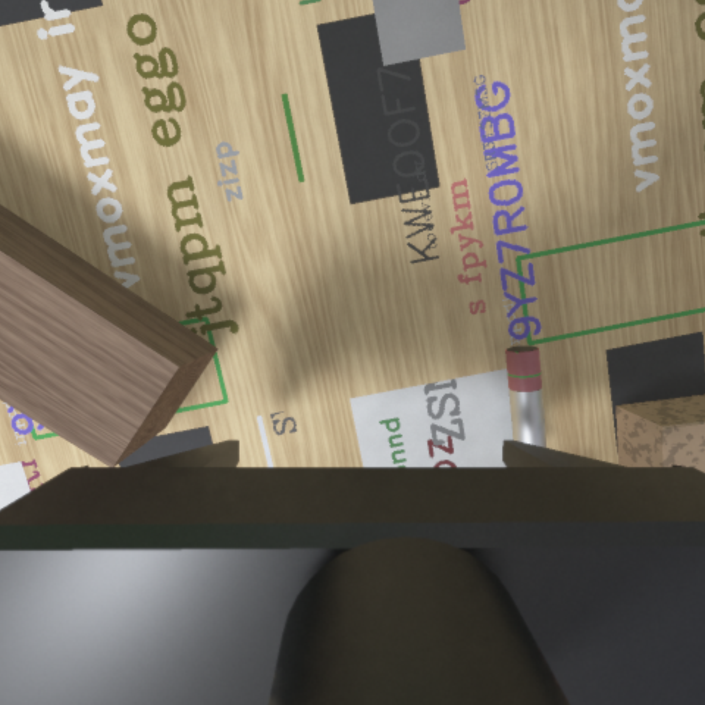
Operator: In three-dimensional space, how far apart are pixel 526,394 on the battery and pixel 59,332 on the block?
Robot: 0.187 m
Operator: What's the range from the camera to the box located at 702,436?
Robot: 0.153 m
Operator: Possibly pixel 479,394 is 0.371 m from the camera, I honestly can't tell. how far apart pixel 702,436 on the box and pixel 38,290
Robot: 0.264 m
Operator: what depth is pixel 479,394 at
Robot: 0.179 m
